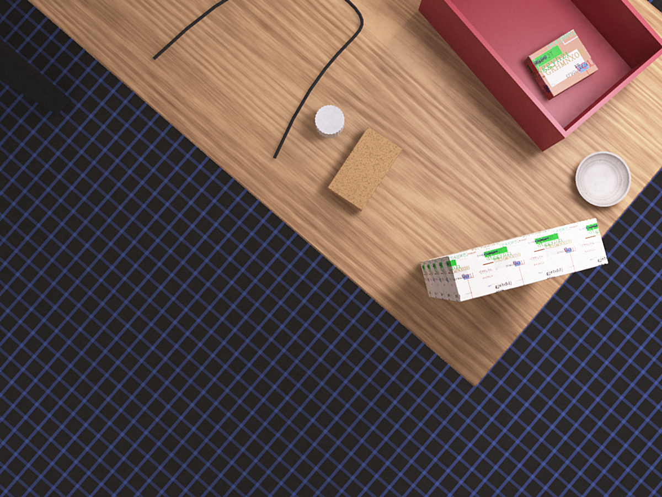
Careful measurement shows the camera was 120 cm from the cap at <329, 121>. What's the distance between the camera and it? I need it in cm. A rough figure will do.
120 cm.
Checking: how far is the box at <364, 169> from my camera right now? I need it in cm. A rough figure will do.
120 cm.
